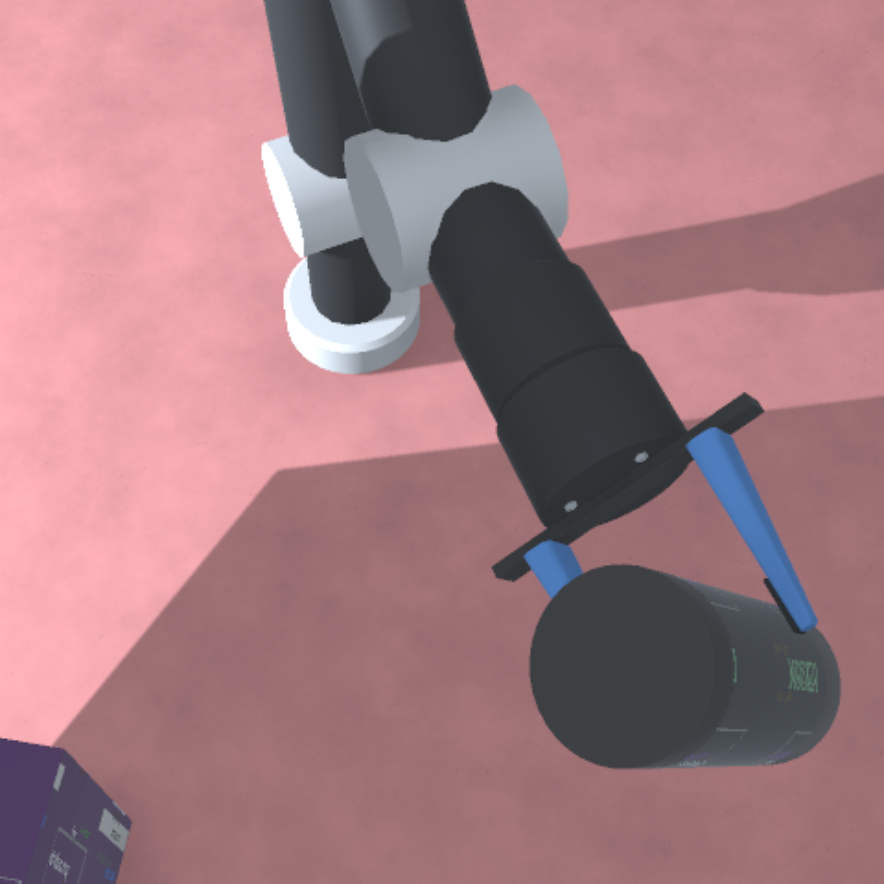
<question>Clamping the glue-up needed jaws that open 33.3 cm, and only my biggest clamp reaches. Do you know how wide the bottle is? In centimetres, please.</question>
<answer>about 5.8 cm</answer>
